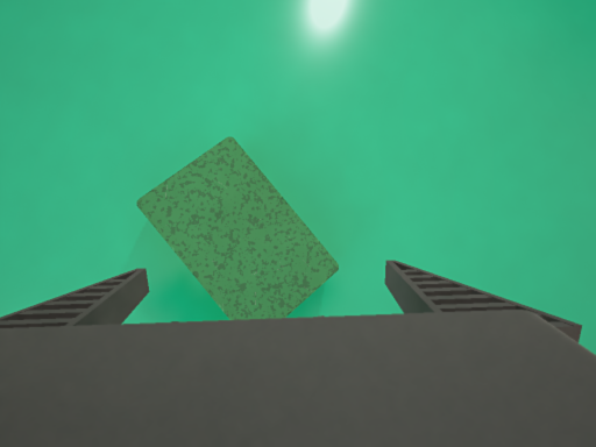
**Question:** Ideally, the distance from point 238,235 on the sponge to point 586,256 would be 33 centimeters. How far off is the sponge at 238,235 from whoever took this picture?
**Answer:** 16.9 centimeters

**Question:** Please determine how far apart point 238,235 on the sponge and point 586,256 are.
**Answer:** 25.1 centimeters

